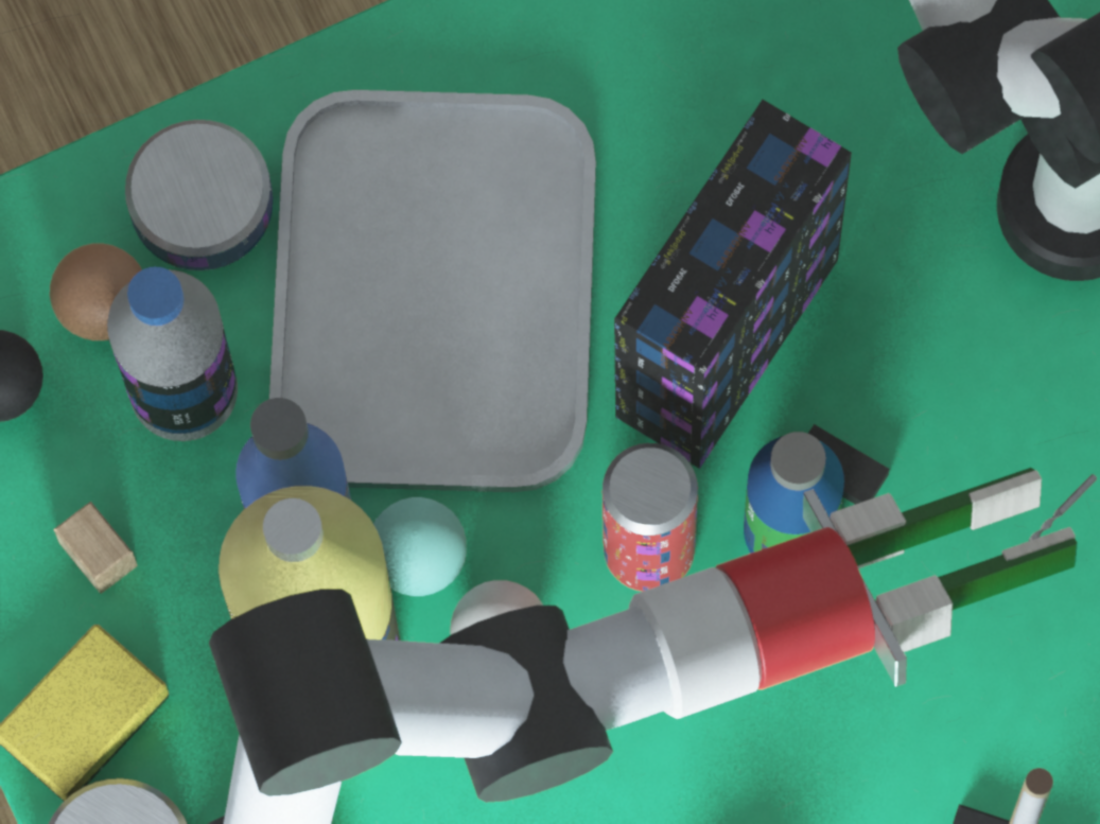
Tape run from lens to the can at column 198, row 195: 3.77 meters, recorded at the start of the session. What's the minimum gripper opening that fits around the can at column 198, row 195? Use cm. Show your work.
Depth ≈ 377.0 cm (your figure)
Endpoints: (129, 215), (268, 175)
Apparent size = √((268 − 129)² + (215 − 175)²) = 145 px
Focal length ≈ 4880 px
Real size = depth × apparent size ÷ focal length = 377.0 × 145 ÷ 4880 = 11.2 cm
